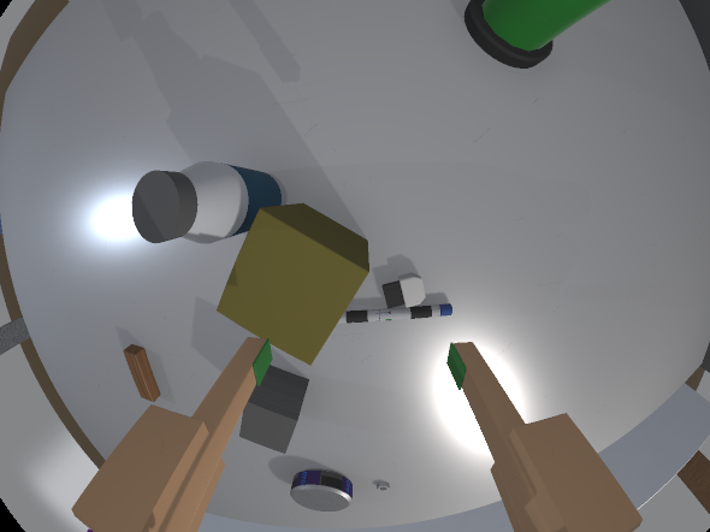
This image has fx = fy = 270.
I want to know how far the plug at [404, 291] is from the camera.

approx. 21.5 centimeters

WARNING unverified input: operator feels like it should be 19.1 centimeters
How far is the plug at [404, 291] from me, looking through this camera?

approx. 21.5 centimeters

